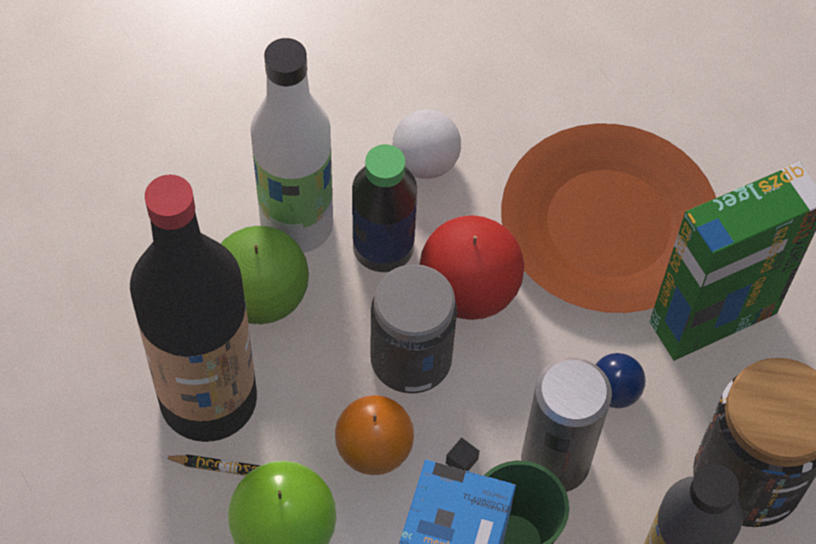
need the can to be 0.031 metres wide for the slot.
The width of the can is 0.051 metres.
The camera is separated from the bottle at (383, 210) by 1.285 metres.
